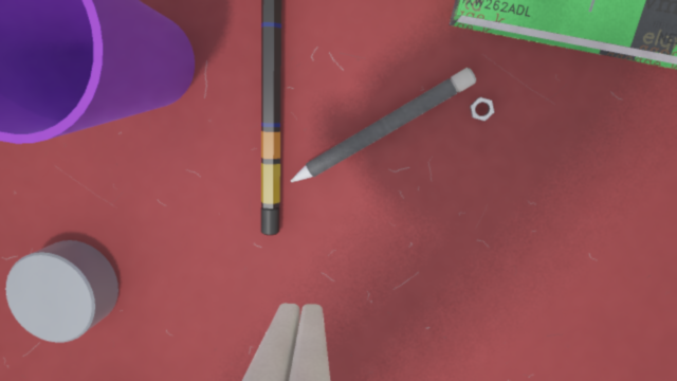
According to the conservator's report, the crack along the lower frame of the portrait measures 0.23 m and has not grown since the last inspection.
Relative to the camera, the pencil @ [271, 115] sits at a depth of 0.22 m.
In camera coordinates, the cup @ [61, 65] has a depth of 0.2 m.
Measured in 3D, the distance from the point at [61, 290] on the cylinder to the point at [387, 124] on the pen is 0.19 m.
